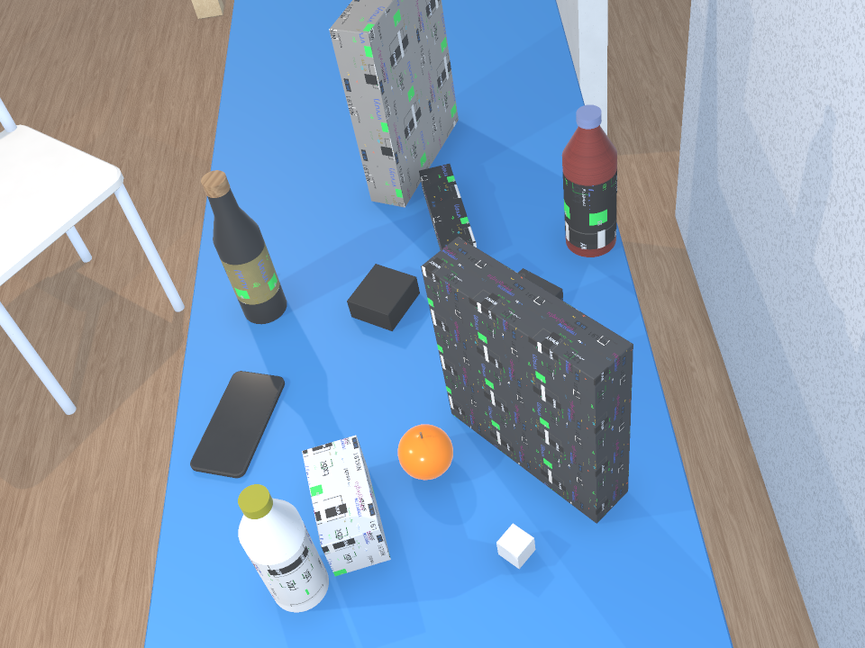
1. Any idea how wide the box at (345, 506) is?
6.5 cm
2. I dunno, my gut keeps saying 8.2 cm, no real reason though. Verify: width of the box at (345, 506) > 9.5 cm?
No
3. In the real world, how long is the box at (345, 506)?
13.8 cm
